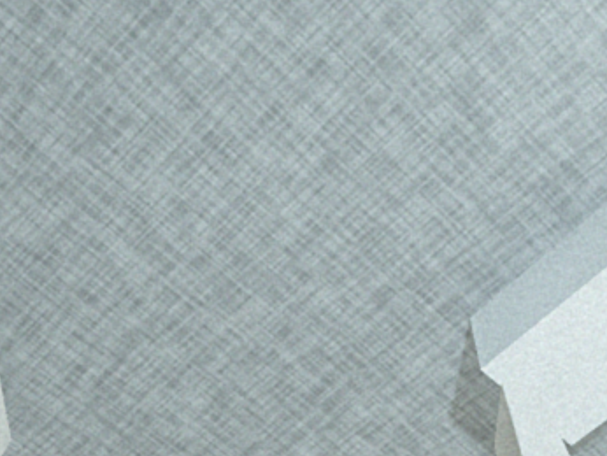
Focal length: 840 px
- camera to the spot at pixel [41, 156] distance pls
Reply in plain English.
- The spot at pixel [41, 156] sits about 13.5in away.
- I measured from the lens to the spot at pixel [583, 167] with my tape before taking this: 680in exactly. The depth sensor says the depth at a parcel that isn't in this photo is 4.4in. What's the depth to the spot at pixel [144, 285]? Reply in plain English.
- Depth: 14.4in.
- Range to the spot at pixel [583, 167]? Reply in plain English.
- That 680in doesn't fit this picture. I'd estimate 13in.
